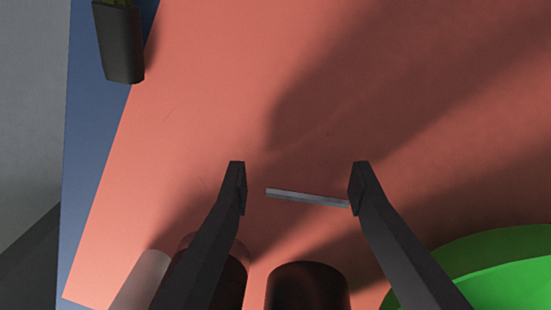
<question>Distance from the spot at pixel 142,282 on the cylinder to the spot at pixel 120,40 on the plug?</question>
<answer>16.7 cm.</answer>
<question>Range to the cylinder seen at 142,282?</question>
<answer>19.6 cm.</answer>
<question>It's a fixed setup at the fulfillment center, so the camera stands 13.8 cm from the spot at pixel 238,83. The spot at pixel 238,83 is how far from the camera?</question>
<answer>13.8 cm.</answer>
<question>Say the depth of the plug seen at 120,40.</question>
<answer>11.7 cm.</answer>
